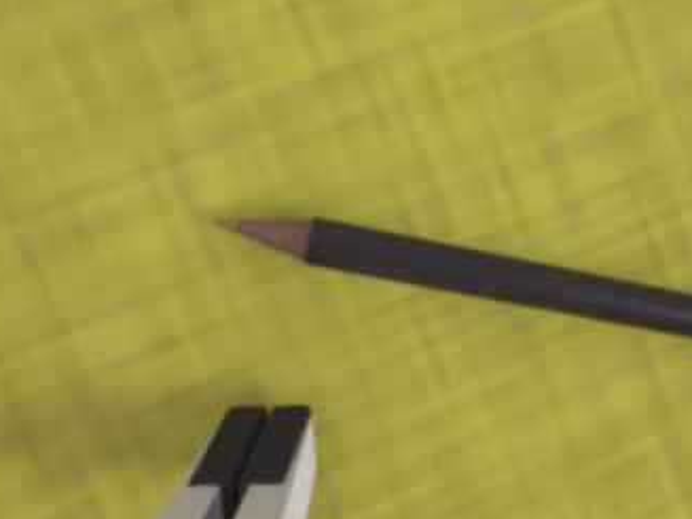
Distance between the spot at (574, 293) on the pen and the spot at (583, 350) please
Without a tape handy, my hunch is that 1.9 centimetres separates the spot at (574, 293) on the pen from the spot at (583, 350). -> 1.7 centimetres
